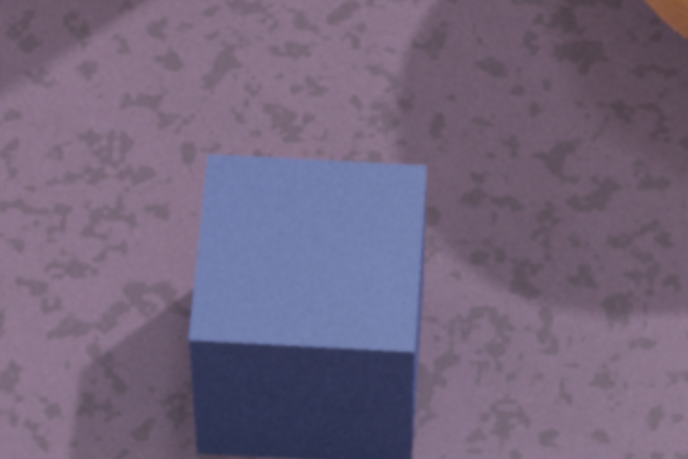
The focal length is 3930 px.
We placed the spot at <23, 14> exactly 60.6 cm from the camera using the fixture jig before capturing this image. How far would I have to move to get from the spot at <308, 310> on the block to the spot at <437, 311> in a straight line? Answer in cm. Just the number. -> 4.1
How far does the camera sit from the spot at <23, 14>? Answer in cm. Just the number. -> 60.6
